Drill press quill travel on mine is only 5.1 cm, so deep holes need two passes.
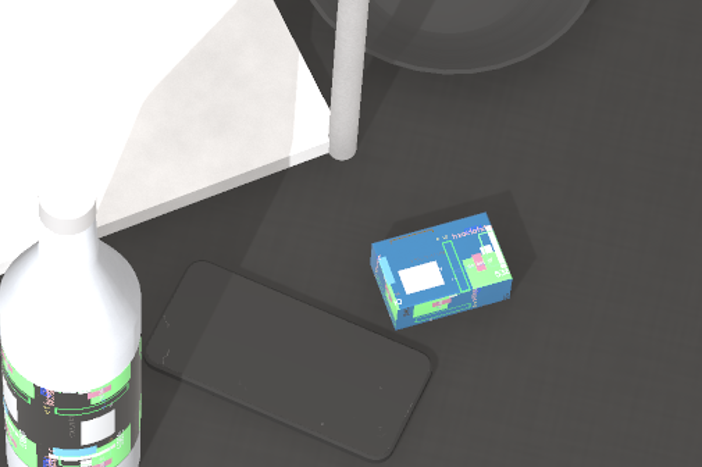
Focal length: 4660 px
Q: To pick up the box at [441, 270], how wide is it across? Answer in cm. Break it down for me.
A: Depth ≈ 268.2 cm
Endpoints: (429, 228), (453, 313)
Apparent size = √((453 − 429)² + (313 − 228)²) = 88 px
Actual size = depth × apparent size ÷ focal length = 268.2 × 88 ÷ 4660 = 5.1 cm
